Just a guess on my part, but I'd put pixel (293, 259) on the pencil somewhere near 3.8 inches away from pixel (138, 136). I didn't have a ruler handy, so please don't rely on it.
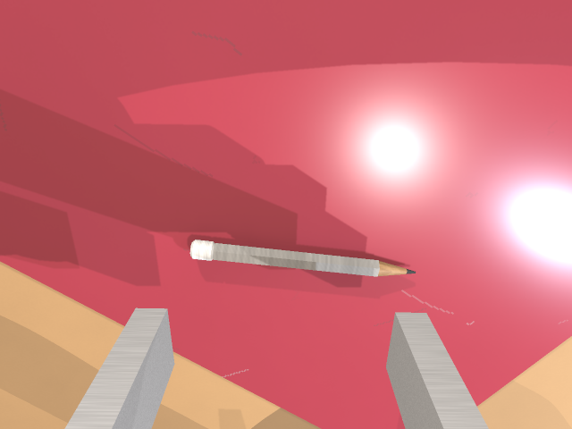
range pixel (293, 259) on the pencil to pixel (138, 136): 2.8 inches
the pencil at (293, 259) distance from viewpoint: 5.6 inches
